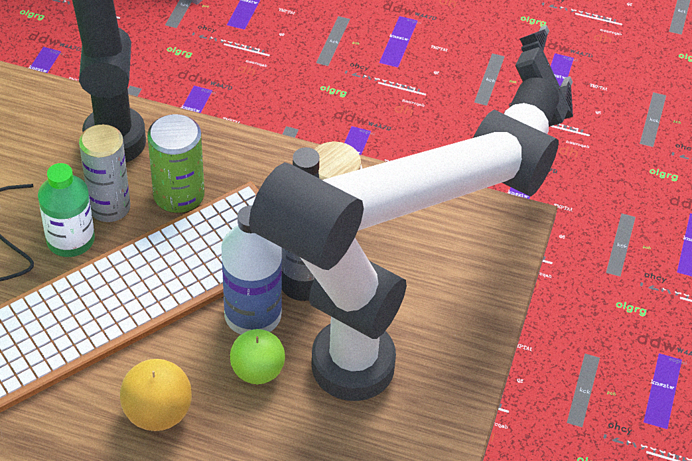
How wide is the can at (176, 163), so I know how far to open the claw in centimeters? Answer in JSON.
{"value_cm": 6}
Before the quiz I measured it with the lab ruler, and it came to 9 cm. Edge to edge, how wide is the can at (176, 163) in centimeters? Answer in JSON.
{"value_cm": 9}
